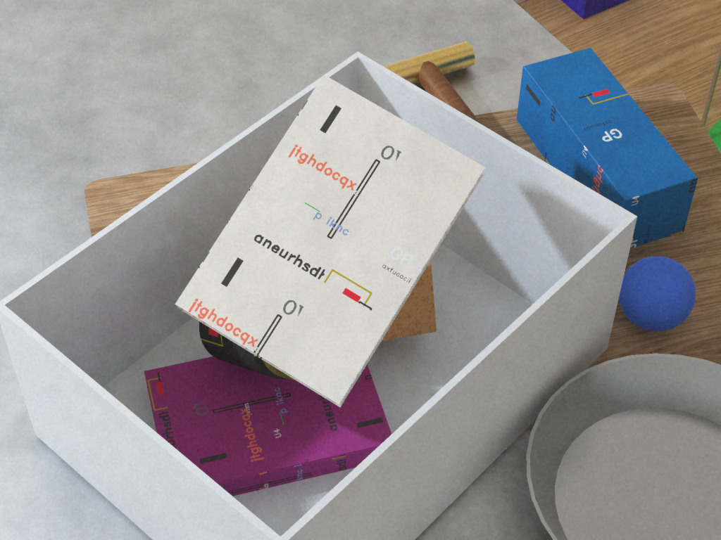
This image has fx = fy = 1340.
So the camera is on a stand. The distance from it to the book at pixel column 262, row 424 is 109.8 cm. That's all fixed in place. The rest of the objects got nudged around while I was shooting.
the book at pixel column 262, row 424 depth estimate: 109.8 cm
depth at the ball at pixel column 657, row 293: 114.9 cm
